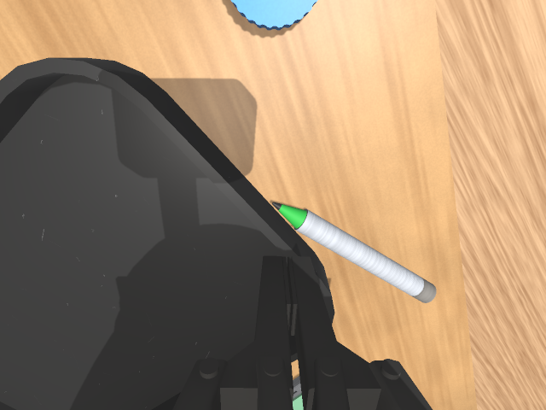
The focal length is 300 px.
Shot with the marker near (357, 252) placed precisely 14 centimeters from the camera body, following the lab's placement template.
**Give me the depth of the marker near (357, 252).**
According to the information above, 14 centimeters.

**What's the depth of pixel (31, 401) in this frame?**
It's 19.6 centimeters away.

